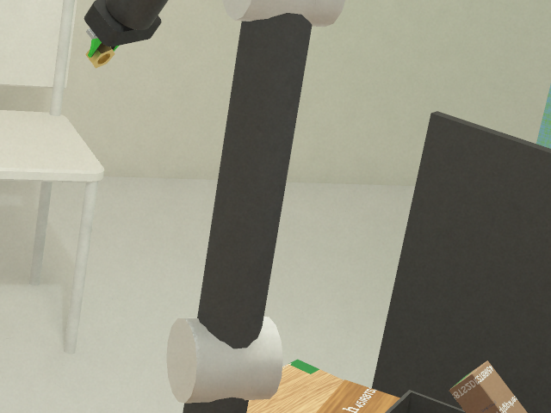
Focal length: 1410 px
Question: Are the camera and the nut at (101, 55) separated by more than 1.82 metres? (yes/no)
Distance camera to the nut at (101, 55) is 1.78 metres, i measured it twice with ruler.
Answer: No

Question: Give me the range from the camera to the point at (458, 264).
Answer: The depth is 1.93 metres.

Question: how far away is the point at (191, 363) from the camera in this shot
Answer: That's 1.37 metres.

